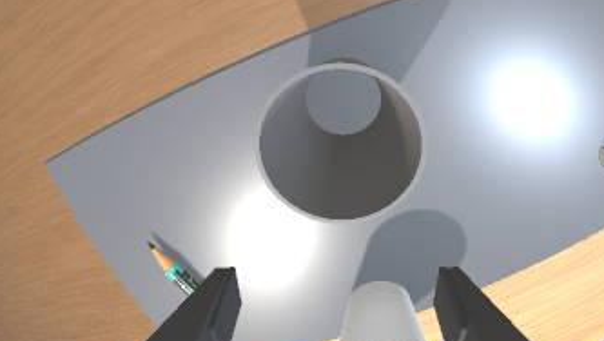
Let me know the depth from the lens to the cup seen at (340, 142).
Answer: 288 millimeters
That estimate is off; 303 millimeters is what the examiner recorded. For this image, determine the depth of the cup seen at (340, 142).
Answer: 303 millimeters
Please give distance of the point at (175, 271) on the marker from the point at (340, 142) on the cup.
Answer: 227 millimeters
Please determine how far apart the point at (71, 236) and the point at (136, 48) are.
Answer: 907 millimeters
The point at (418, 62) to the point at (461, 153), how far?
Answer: 90 millimeters
